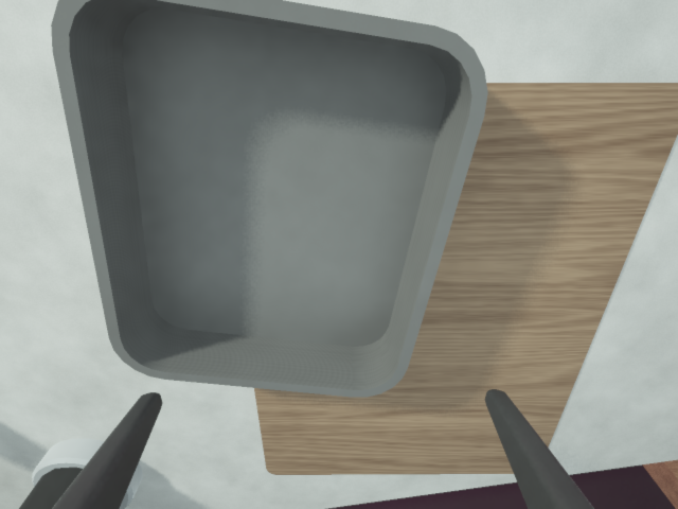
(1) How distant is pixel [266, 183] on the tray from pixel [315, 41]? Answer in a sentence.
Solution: Taking depth into account, pixel [266, 183] on the tray and pixel [315, 41] are 0.081 m apart.
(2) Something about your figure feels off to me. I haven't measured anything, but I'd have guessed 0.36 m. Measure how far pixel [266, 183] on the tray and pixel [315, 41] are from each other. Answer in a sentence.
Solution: The vector from pixel [266, 183] on the tray to pixel [315, 41] has a length of 0.081 m.
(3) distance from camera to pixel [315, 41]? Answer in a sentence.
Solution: The camera is separated from pixel [315, 41] by 0.187 m.
